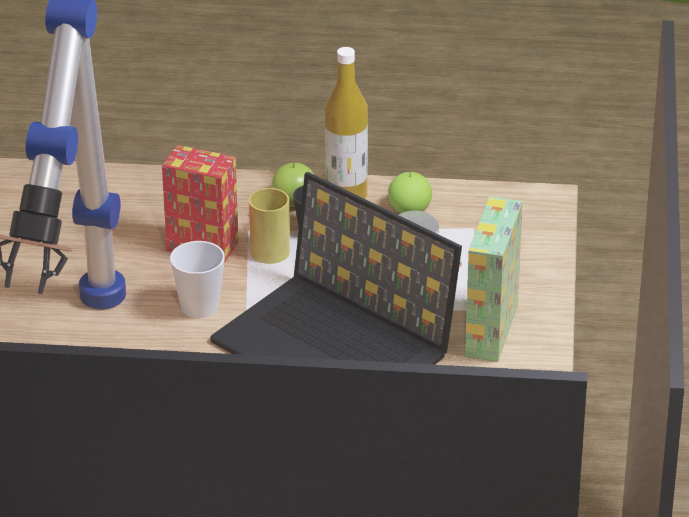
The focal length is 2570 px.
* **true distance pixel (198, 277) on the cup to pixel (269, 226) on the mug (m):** 0.2
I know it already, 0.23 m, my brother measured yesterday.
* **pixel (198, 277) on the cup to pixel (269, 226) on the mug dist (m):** 0.23
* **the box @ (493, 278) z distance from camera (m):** 4.73
